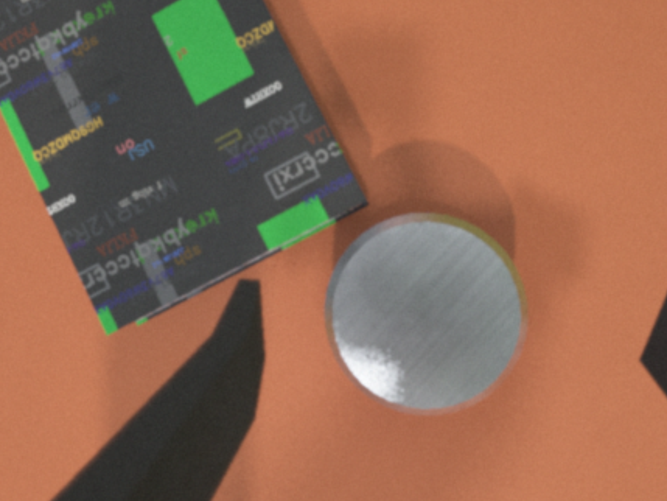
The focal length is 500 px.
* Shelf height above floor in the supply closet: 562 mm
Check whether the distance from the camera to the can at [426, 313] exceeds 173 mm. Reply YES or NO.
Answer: YES
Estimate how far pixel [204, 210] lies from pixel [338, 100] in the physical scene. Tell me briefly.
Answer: Close to 85 mm.
